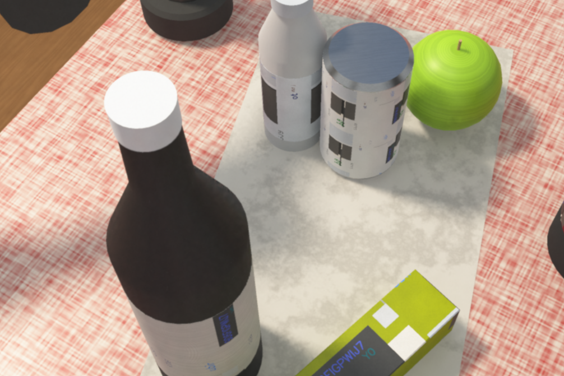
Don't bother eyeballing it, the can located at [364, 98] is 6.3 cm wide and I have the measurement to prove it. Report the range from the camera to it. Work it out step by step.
Physical span = 6.3 cm, as given
Edge pixels: (321, 93), (405, 107)
Apparent span = sqrt((405 - 321)**2 + (107 - 93)**2) = 85 px
Focal length ~ 810 px
Distance from the camera = focal length * physical span / apparent span = 810 * 6.3 / 85 = 60.0 cm
